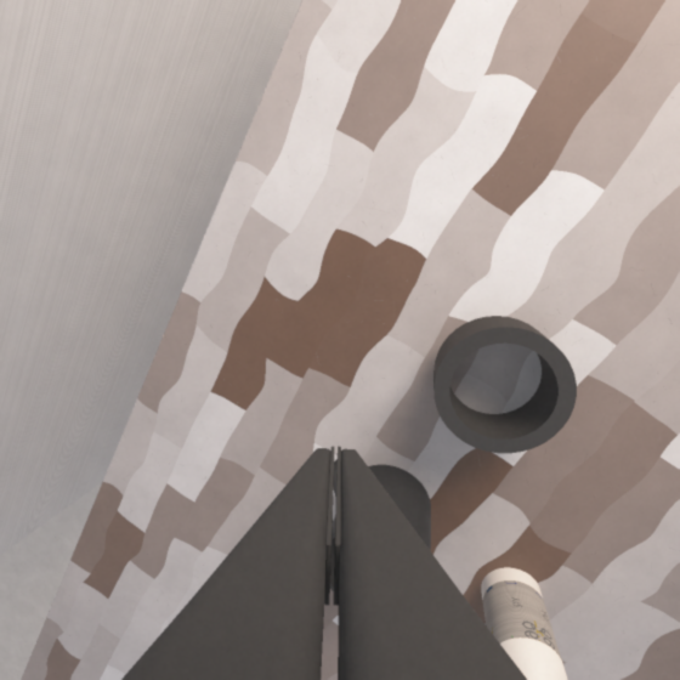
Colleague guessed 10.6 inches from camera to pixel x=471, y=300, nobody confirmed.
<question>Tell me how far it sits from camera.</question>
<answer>The camera is 13.1 inches from pixel x=471, y=300.</answer>
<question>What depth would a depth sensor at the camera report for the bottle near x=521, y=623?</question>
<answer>The camera is 12.8 inches from the bottle near x=521, y=623.</answer>
